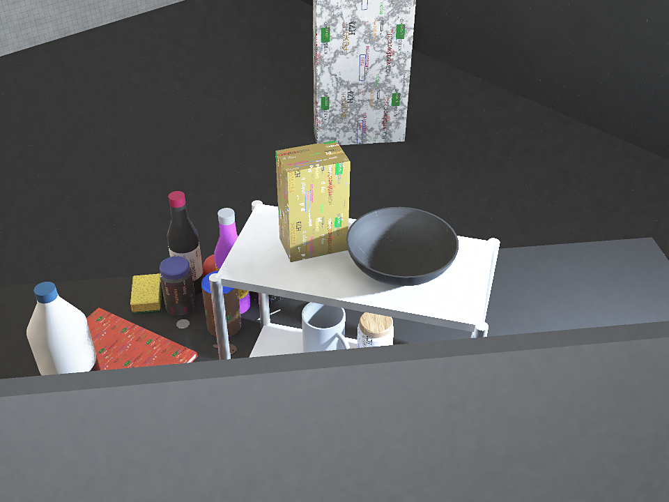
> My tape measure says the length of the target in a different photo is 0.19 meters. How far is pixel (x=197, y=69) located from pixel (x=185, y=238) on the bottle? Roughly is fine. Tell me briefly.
Looks like 2.66 meters.
